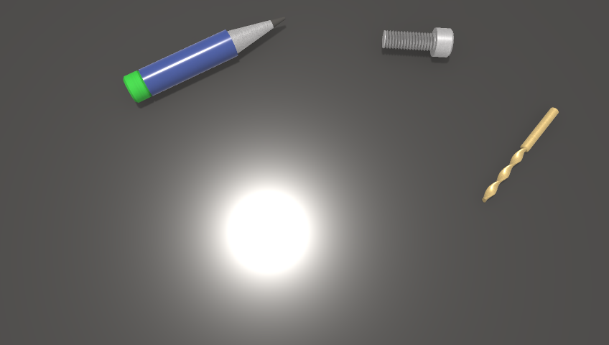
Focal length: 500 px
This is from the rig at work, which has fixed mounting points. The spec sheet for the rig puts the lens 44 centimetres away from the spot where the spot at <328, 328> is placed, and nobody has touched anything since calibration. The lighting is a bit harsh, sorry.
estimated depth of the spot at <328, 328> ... 44 centimetres
